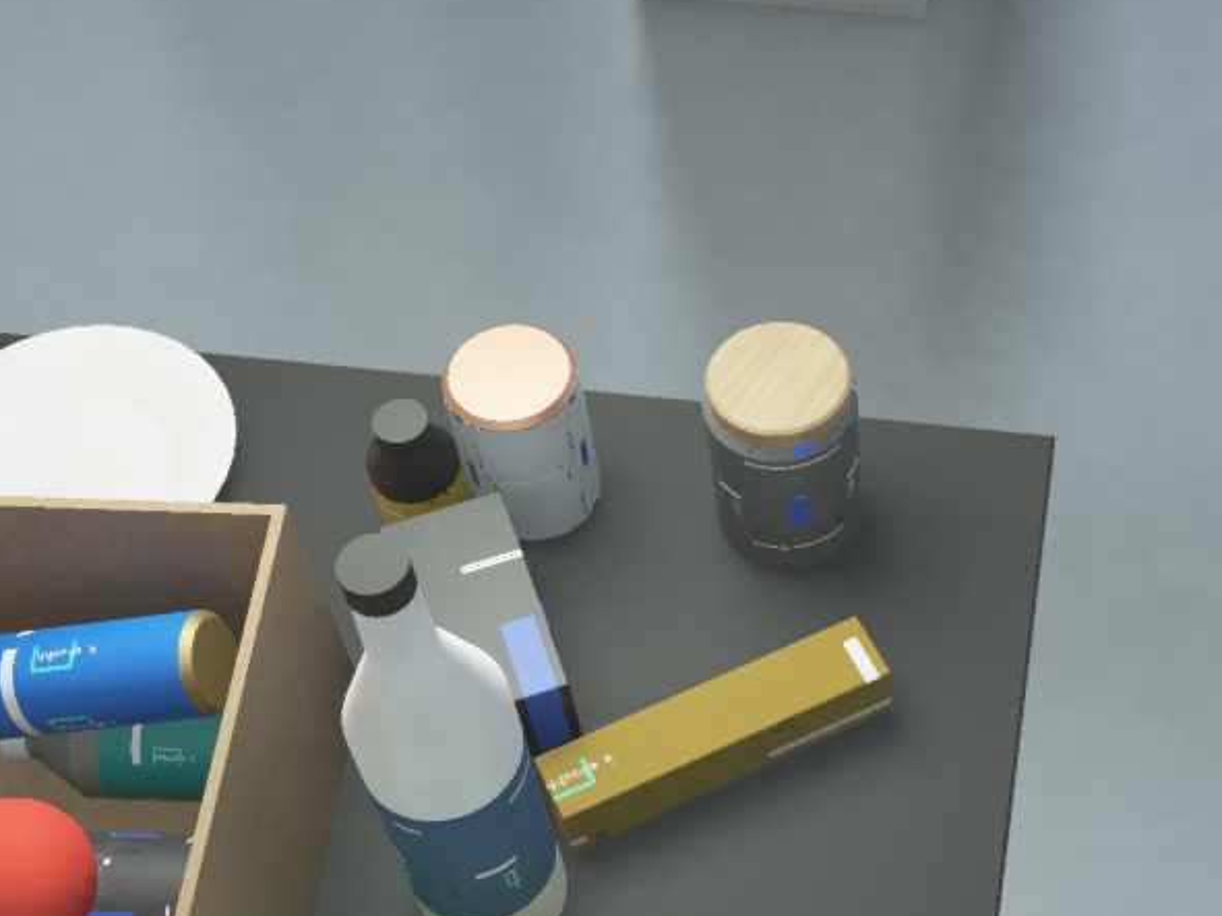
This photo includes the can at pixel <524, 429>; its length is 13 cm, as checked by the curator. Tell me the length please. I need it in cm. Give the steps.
Physical size = 13.0 cm, as given
Answer: 13.0 cm
